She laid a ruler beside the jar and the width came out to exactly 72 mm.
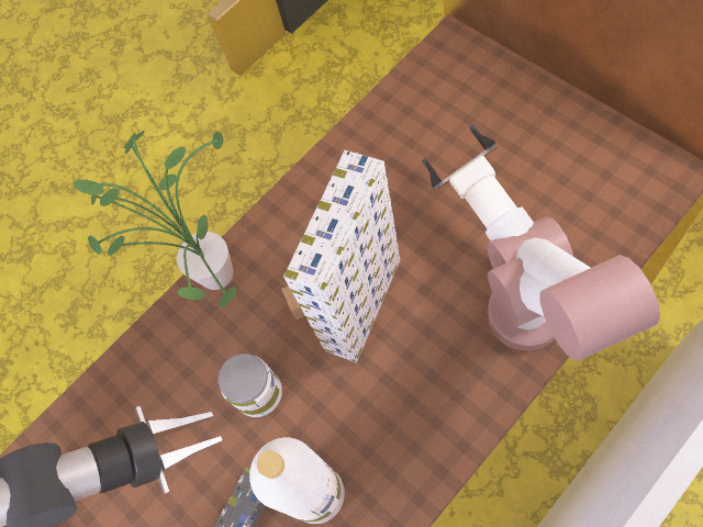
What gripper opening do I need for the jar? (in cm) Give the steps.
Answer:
True size ≈ 7.2 cm (your figure)
There's nothing to calculate: the width is 7.2 cm.
